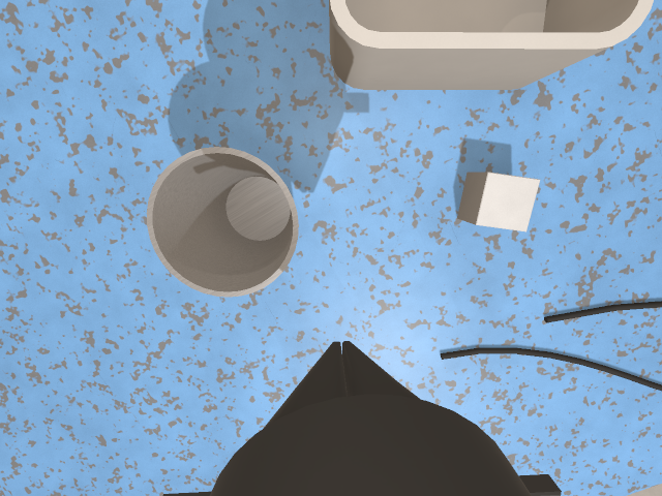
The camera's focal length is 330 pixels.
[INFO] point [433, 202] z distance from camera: 25.8 cm
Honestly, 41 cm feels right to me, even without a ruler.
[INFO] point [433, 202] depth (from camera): 25.8 cm
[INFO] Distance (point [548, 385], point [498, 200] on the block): 18.8 cm
